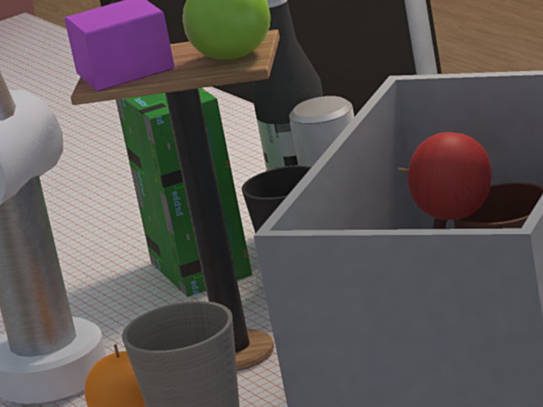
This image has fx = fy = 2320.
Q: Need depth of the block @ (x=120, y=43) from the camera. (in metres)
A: Roughly 1.71 meters
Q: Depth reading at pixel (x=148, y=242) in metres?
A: Roughly 2.02 meters
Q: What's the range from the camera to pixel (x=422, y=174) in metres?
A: Roughly 1.74 meters
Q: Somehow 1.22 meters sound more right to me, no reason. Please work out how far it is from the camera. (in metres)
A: Roughly 1.74 meters
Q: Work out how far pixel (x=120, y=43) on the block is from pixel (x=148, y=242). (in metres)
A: Roughly 0.35 meters
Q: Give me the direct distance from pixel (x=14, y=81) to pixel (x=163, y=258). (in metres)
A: Roughly 0.64 meters
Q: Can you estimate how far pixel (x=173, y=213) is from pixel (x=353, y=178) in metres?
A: Roughly 0.22 meters
